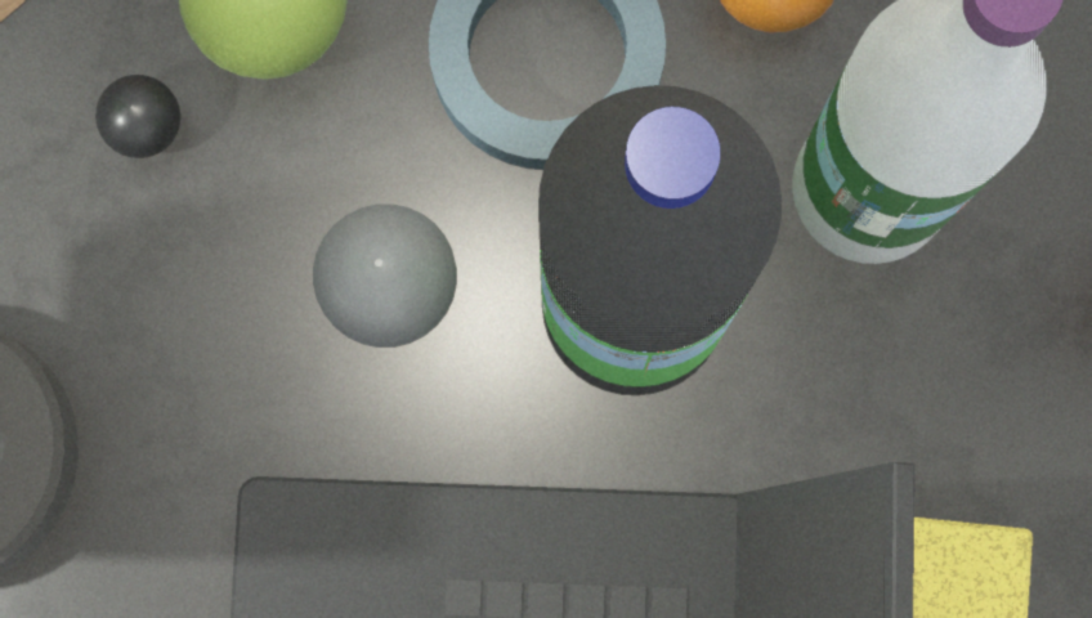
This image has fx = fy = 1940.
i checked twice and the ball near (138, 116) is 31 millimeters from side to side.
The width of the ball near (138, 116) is 31 millimeters.
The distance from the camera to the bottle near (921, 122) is 585 millimeters.
